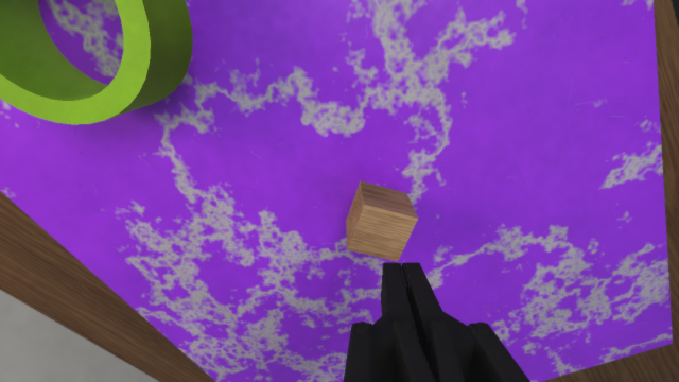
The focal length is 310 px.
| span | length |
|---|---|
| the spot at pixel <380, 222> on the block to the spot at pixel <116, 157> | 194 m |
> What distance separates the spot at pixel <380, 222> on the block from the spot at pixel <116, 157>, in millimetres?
It looks closer to 194 mm, so I'd double-check that 194 m.
